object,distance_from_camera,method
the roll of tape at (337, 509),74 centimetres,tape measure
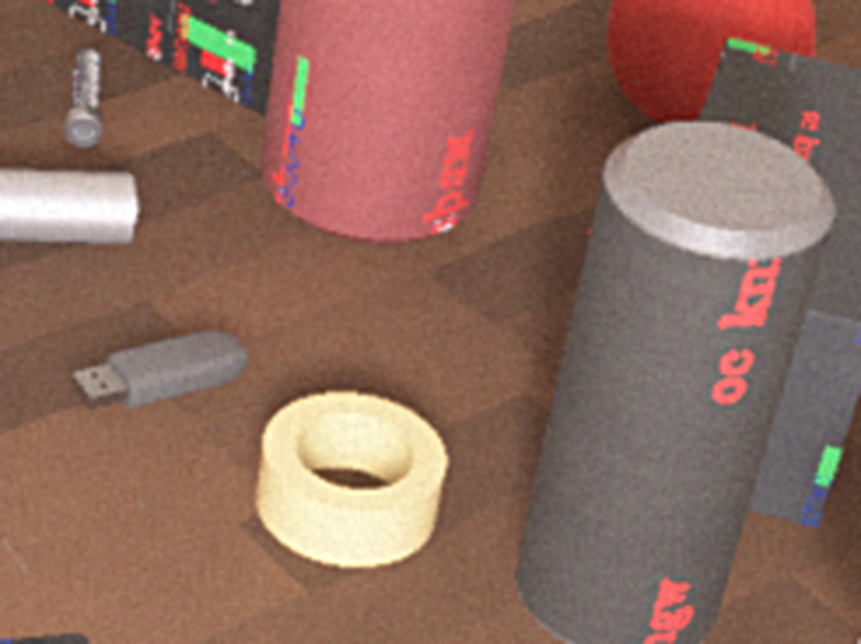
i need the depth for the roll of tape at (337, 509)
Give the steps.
Depth = 74.0 cm (given)
No estimate is needed, so the answer is 74.0 cm.
